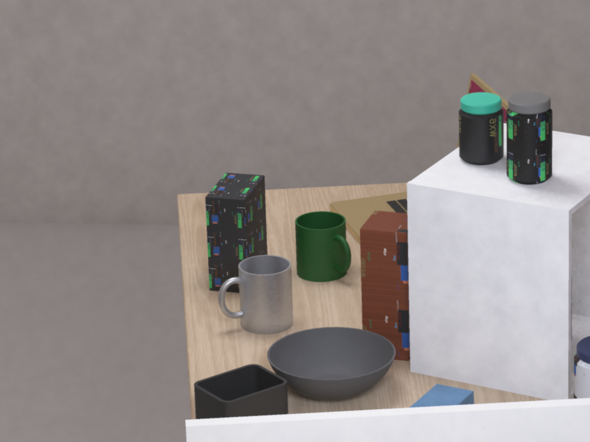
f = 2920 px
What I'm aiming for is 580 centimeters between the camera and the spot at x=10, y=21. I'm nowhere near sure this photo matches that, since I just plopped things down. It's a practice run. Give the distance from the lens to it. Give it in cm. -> 699 centimeters
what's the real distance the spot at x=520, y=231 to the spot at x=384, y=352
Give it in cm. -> 30 centimeters
